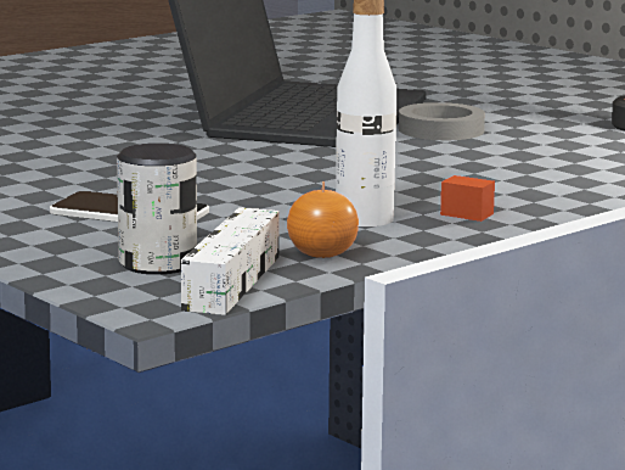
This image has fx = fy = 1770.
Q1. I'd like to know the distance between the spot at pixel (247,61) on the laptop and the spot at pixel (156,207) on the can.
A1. 74 centimeters

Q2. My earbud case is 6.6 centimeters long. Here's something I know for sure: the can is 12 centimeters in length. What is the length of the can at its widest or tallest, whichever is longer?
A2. 12 centimeters

